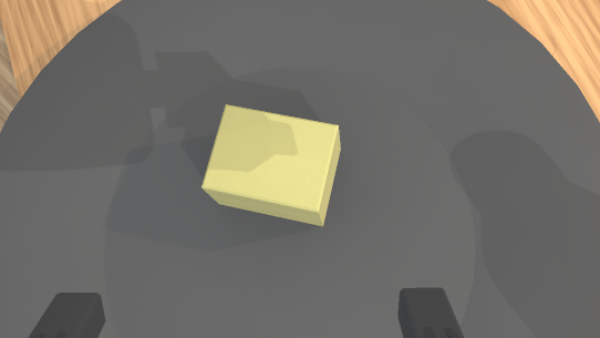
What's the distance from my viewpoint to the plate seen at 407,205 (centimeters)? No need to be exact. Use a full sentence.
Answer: The distance from the camera to the plate seen at 407,205 is 22cm.
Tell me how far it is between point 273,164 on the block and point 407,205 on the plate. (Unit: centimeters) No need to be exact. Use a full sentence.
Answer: The direct distance between point 273,164 on the block and point 407,205 on the plate works out to 6cm.
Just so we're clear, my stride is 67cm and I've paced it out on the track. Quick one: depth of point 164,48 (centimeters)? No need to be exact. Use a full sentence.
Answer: The camera sees point 164,48 at a depth of 24cm.
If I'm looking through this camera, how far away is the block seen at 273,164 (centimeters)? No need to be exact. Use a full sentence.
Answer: The camera depth at the block seen at 273,164 is 20cm.
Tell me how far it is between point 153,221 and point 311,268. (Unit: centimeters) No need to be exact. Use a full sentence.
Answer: The Euclidean distance from point 153,221 to point 311,268 measures 7cm.
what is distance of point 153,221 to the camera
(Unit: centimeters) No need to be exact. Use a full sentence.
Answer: The distance between the lens and point 153,221 is 23cm.
